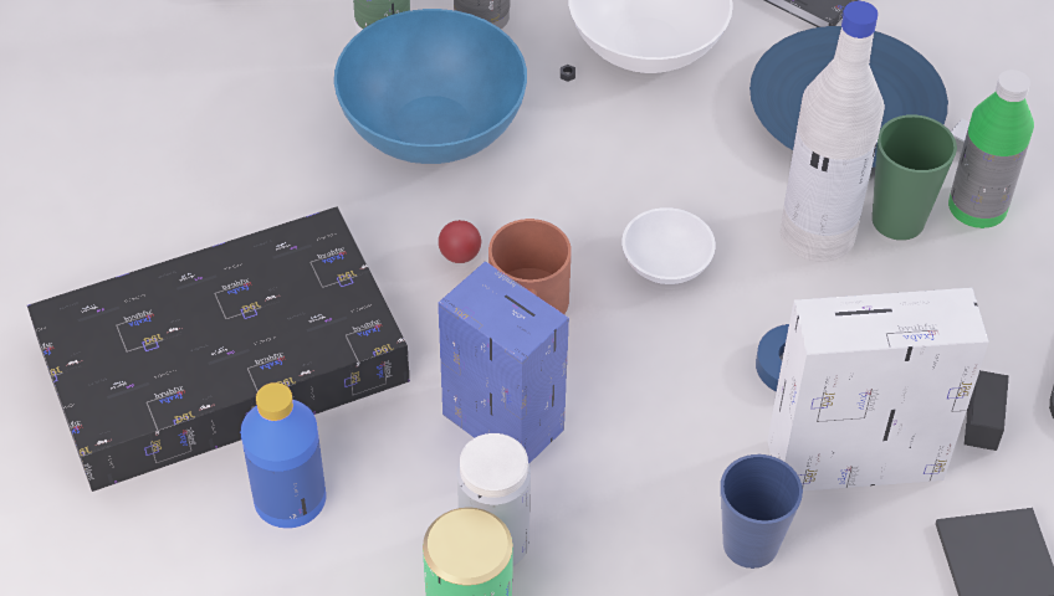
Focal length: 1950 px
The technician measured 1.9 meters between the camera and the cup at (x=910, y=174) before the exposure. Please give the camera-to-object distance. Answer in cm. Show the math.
Distance ~ 190.0 cm (given)
No estimate is needed, so the answer is 190.0 cm.
